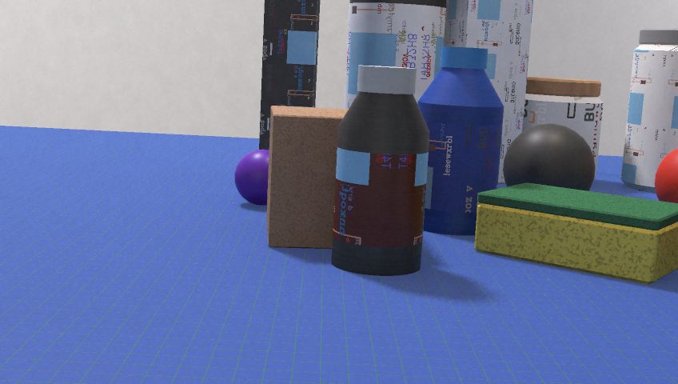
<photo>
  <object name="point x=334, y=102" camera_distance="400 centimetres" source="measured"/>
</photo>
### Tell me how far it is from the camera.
400 centimetres

